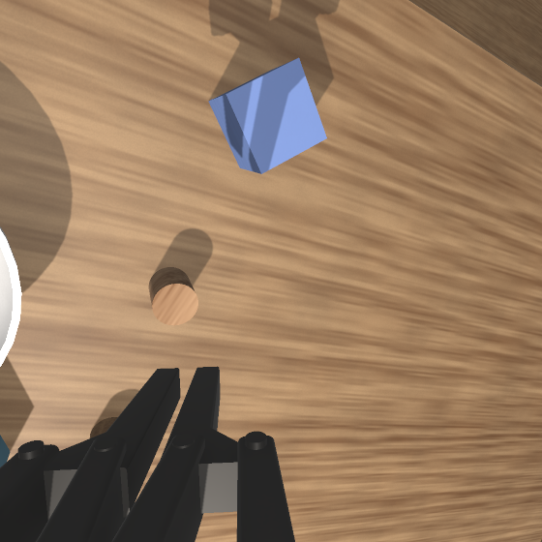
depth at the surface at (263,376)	0.27 m
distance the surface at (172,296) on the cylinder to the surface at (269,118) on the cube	0.1 m
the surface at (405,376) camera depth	0.321 m
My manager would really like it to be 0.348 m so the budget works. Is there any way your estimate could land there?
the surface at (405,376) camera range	0.321 m
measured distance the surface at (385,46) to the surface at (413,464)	0.353 m
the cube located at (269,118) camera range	0.177 m
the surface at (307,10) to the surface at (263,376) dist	0.225 m
